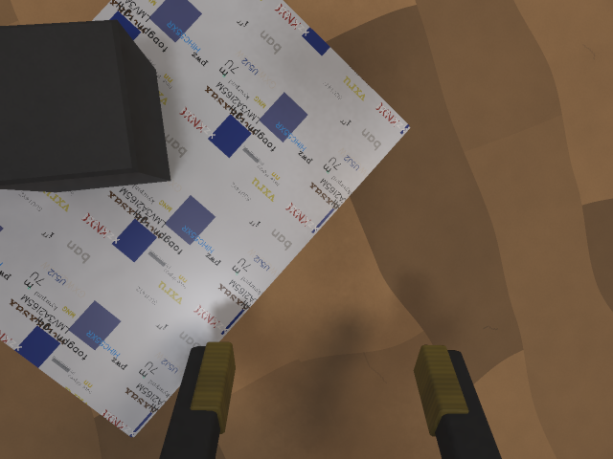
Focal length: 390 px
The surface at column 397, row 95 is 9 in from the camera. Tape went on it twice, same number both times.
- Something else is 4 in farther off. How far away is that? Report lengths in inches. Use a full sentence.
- Going by the figure you gave, it's 13 in.
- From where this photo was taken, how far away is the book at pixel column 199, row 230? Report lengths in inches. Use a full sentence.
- The depth of the book at pixel column 199, row 230 is 8 in.
